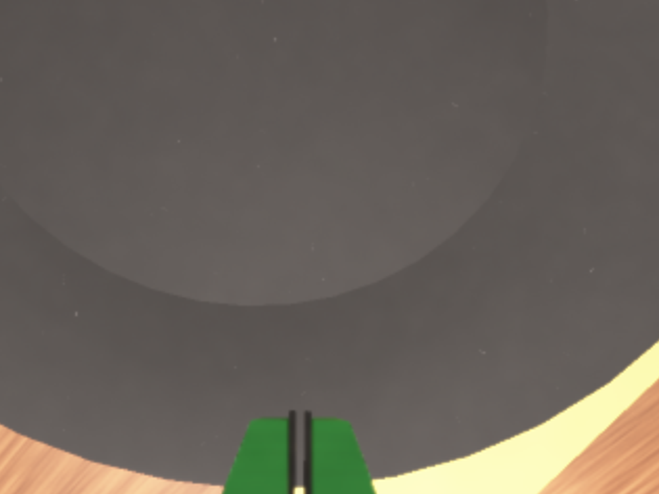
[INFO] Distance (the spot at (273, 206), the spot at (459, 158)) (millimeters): 50
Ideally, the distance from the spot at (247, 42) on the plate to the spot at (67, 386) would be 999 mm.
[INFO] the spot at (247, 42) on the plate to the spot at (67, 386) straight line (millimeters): 115
